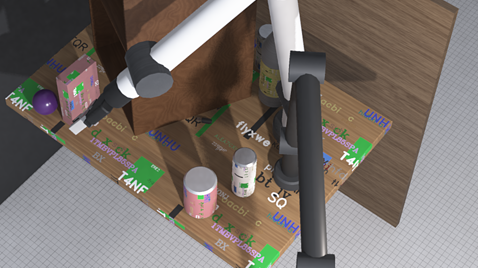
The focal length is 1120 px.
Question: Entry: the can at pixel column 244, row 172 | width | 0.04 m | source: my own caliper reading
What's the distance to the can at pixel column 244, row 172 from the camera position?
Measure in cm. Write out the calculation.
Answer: Physical span = 4.0 cm, as given
Endpoints: (232, 171), (255, 172)
Span in pixels = sqrt((255 - 232)^2 + (172 - 171)^2) = 23 px
Distance = focal length * physical span / span in pixels = 1120 * 4.0 / 23 = 194.8 cm
